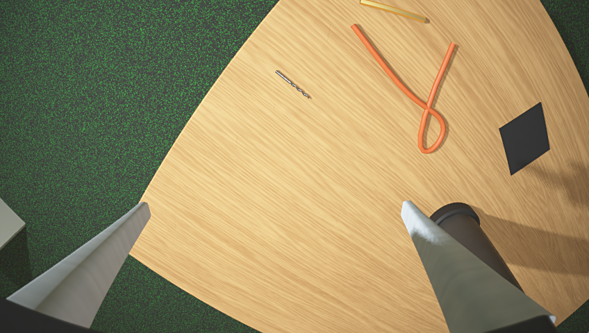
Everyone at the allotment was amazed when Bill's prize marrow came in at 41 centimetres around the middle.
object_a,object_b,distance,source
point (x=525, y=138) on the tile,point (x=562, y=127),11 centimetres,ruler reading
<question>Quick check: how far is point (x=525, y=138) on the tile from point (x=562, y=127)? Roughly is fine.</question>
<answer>11 centimetres.</answer>
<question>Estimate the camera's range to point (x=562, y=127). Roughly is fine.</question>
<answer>43 centimetres.</answer>
